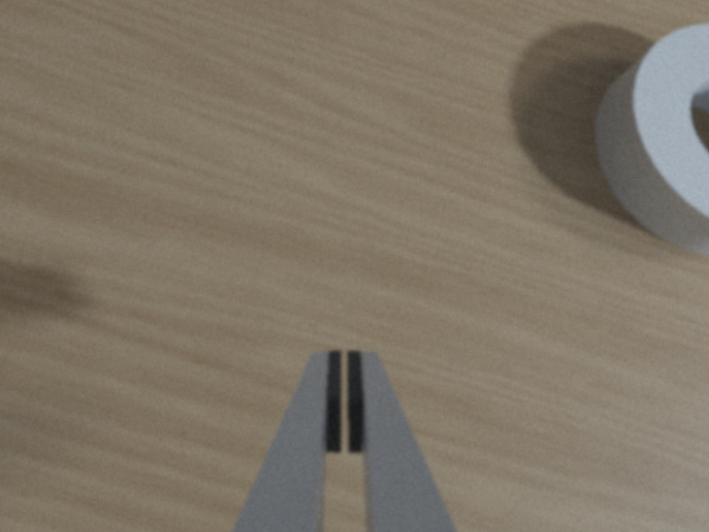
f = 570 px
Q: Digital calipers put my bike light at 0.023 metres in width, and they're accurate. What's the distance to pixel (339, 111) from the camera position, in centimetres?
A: 15.7 cm
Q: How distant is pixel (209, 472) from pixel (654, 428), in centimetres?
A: 11 cm
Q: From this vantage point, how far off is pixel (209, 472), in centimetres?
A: 13.2 cm
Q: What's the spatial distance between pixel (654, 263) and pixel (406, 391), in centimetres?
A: 7.9 cm
